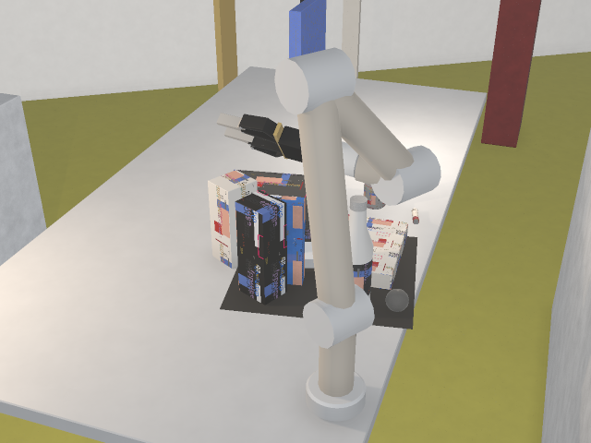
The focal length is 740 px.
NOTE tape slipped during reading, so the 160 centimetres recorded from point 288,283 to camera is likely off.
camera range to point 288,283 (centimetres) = 145
